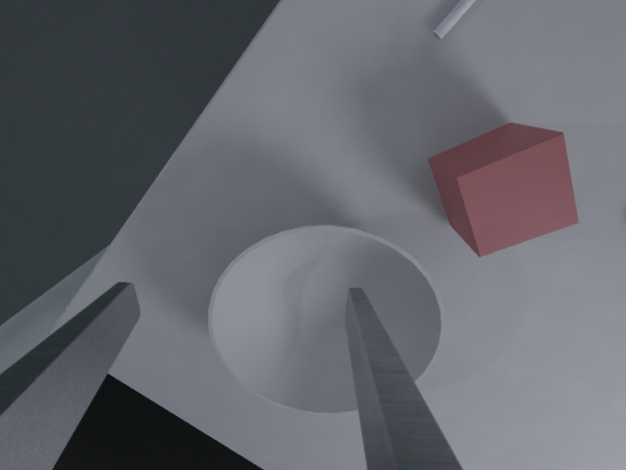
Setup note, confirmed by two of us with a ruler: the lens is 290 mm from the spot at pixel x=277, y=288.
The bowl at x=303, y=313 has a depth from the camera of 301 mm.
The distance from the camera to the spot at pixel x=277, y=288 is 290 mm.
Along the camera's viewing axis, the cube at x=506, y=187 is 199 mm out.
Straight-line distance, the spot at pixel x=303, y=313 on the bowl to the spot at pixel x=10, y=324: 414 mm.
